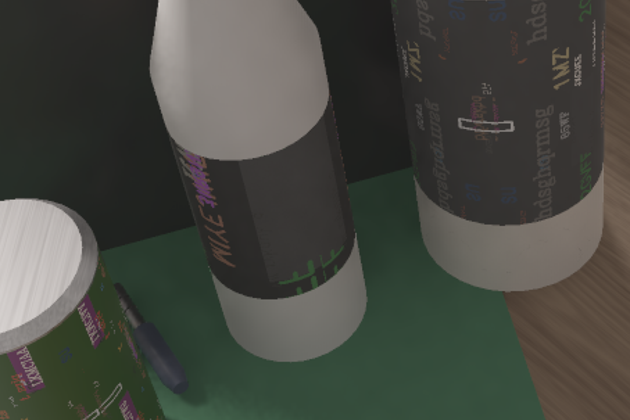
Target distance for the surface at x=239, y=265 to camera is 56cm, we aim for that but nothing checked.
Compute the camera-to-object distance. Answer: 47.3cm from the camera.
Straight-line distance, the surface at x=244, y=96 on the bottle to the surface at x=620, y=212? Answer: Looks like 20.5cm.
